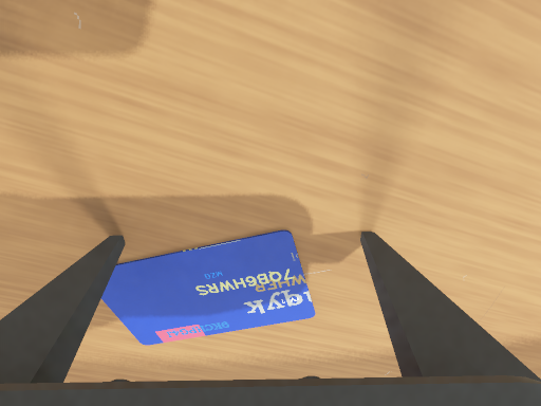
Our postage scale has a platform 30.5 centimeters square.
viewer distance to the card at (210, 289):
13.9 centimeters.
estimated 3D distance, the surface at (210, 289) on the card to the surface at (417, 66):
10.9 centimeters.
